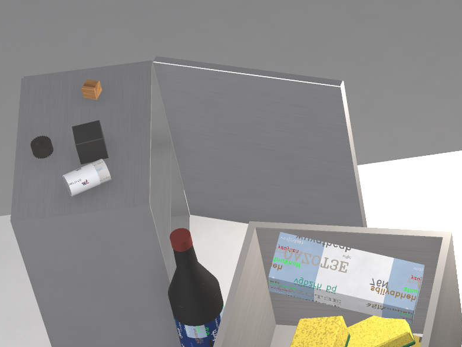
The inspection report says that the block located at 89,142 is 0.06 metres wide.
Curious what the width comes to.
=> 0.06 metres
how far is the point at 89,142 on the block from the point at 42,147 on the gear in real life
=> Approx. 0.12 metres
